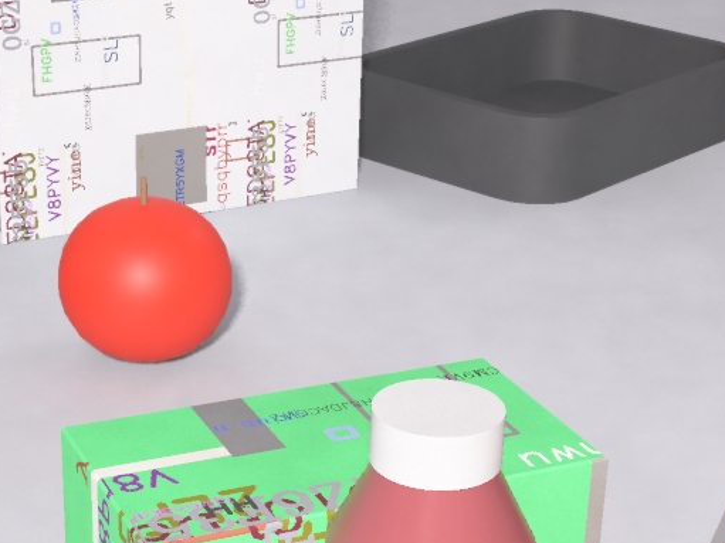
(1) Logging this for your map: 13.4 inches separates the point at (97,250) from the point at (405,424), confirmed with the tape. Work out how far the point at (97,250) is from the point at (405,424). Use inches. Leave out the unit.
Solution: 13.4
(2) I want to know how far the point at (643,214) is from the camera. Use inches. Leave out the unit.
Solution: 40.4
